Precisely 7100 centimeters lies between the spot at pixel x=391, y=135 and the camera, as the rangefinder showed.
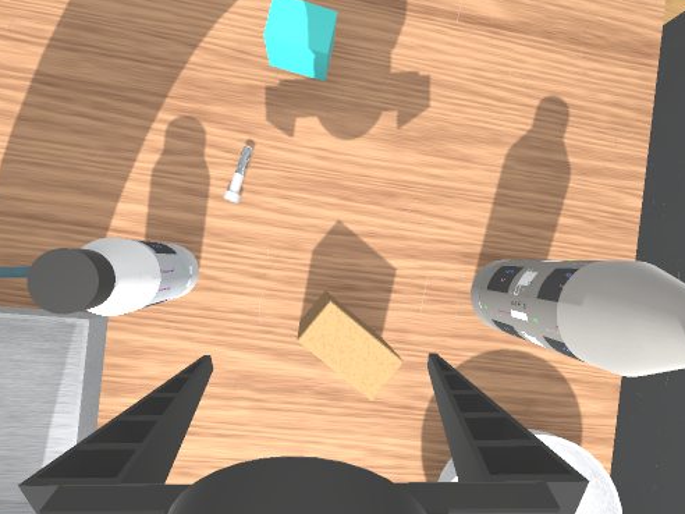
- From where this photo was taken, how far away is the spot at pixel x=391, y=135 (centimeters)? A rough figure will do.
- I think there's been a mix-up: it looks like 28 centimeters, not 7100 centimeters.
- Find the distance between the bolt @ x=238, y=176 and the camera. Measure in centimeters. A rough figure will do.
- 26 centimeters
